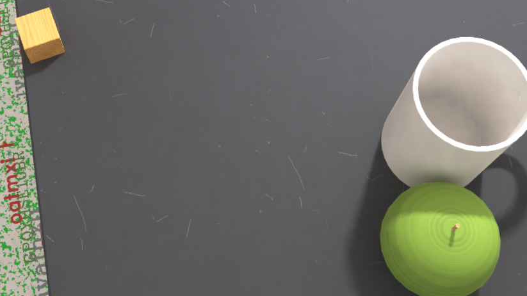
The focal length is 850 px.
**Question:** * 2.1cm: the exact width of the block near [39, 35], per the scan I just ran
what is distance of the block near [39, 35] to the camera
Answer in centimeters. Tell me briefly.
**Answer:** The block near [39, 35] is at a depth of 48.6cm.

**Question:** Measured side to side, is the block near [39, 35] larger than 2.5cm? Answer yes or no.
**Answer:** no

